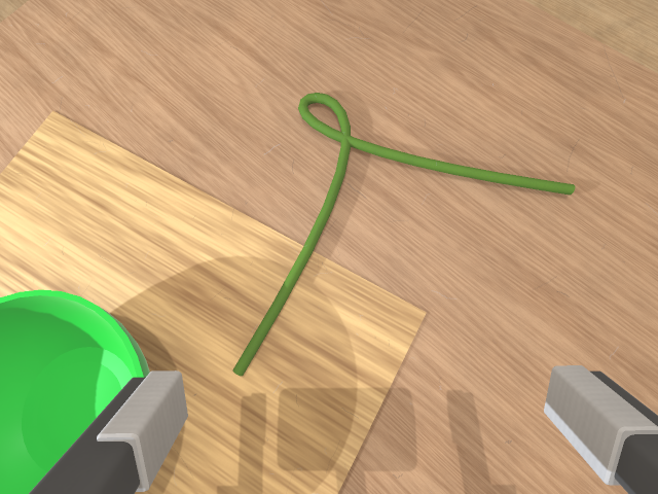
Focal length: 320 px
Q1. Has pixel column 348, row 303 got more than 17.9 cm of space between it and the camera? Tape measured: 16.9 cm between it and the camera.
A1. No.

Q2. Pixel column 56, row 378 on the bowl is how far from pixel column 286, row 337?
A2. It comes to 12.1 cm.

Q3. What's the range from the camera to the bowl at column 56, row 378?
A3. 16.6 cm.

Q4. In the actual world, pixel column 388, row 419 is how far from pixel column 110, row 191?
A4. 20.3 cm

